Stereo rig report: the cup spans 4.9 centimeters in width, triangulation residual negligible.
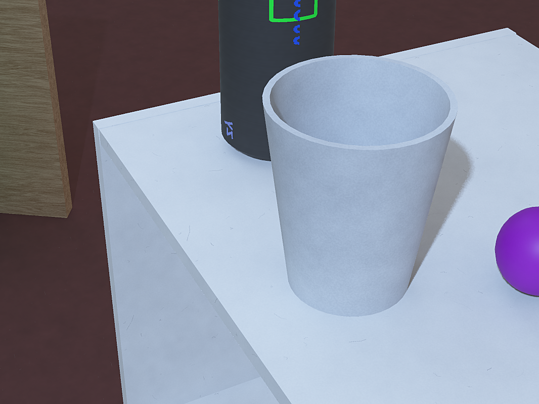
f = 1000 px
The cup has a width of 4.9 centimeters.
